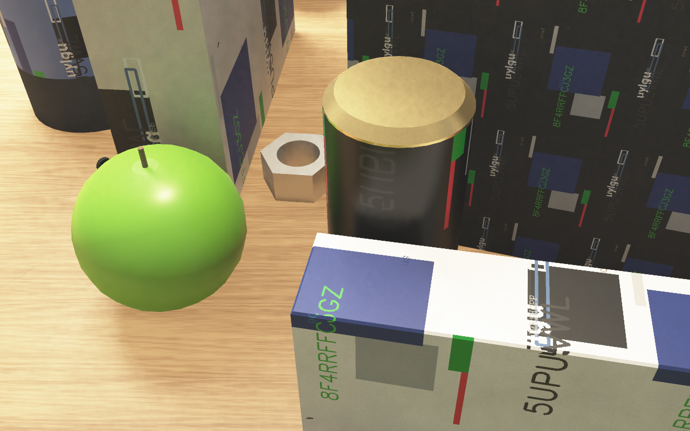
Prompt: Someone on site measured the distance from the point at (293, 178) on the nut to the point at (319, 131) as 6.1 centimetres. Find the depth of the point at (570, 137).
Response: 26.2 centimetres

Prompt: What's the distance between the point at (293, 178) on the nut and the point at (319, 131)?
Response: 6.1 centimetres

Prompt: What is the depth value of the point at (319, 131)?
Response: 38.3 centimetres

